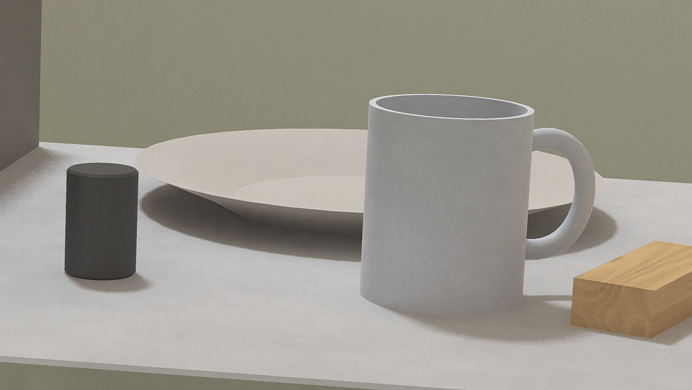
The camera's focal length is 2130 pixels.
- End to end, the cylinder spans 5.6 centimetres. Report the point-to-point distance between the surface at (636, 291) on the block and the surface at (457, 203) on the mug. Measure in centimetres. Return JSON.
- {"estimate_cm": 8.8}
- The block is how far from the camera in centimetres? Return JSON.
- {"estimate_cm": 94}
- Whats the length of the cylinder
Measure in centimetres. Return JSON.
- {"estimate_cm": 5.6}
